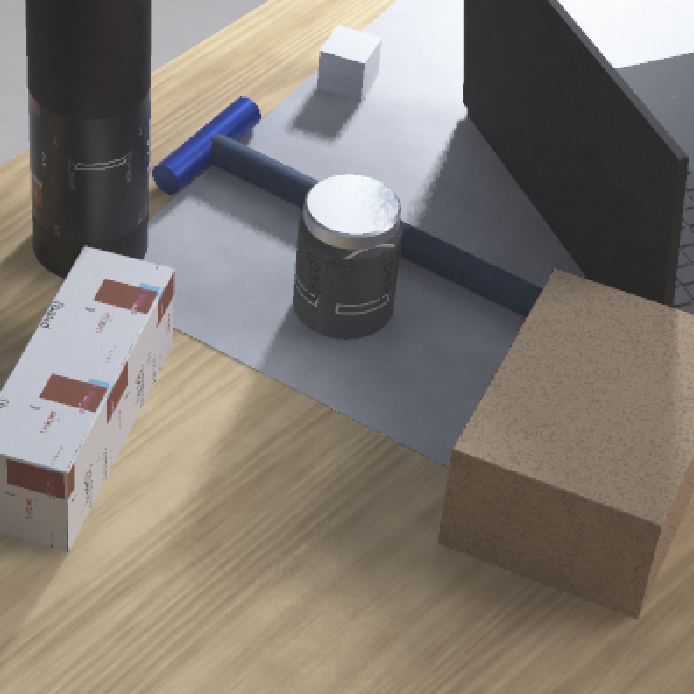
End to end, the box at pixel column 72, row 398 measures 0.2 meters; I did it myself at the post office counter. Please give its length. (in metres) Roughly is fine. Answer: 0.2 meters.
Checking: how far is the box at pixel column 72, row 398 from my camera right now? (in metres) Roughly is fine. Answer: Approximately 1.3 meters.
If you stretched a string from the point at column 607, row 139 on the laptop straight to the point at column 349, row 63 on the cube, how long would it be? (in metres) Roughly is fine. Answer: Approximately 0.3 meters.
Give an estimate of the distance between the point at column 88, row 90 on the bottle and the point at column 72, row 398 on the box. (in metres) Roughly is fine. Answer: Approximately 0.2 meters.
